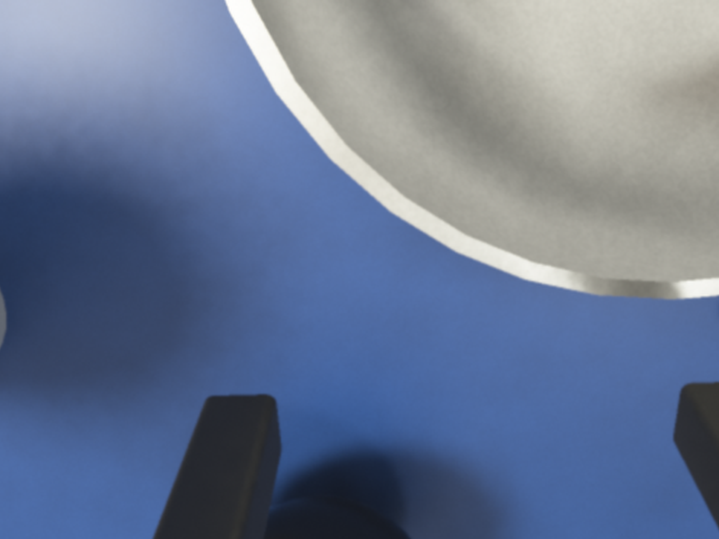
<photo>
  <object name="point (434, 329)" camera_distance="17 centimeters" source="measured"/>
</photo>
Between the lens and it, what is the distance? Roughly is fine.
17 centimeters.
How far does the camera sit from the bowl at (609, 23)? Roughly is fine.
About 13 centimeters.
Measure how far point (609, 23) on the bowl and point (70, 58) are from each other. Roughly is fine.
About 10 centimeters.
